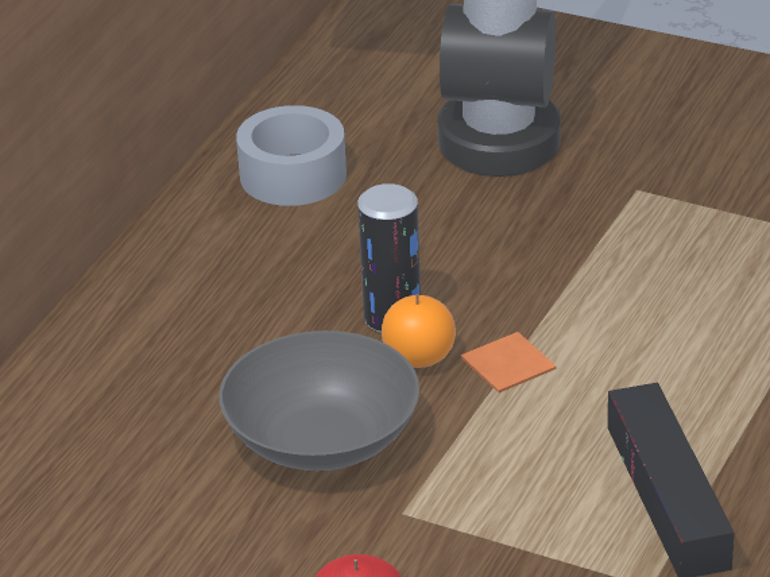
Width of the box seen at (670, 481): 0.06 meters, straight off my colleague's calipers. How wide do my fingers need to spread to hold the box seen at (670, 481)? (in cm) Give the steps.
Actual size: about 6.0 cm (from the question)
So the width is 6.0 cm.
